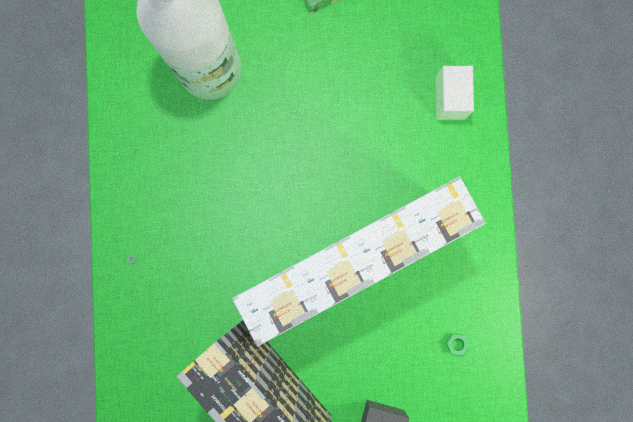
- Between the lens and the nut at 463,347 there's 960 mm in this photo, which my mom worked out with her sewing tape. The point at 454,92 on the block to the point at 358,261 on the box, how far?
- 291 mm
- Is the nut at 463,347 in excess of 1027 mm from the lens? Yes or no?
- no
